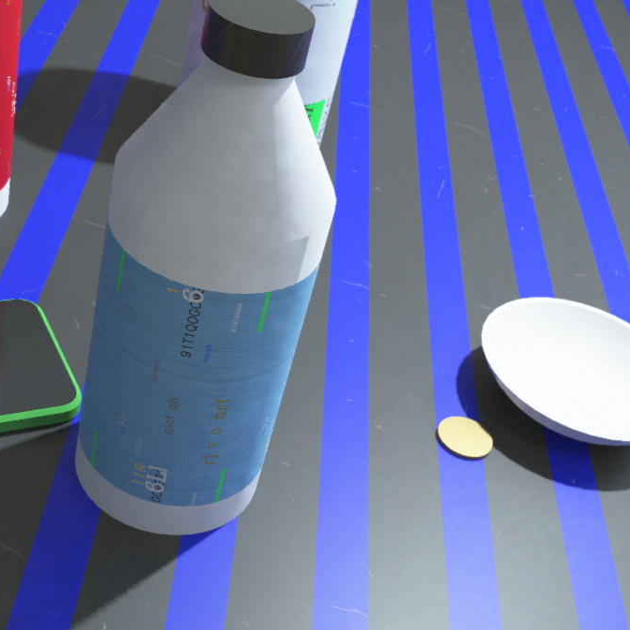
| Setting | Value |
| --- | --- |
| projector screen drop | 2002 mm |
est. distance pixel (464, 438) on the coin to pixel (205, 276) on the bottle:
179 mm.
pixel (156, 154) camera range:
315 mm.
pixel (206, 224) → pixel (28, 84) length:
346 mm.
